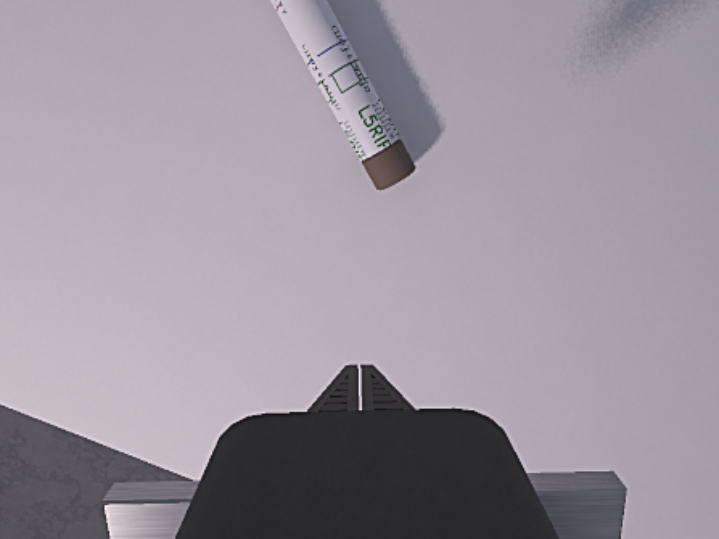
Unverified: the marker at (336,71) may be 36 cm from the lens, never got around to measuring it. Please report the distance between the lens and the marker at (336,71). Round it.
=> About 20 cm.
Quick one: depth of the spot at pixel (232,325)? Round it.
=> Roughly 25 cm from the viewpoint.
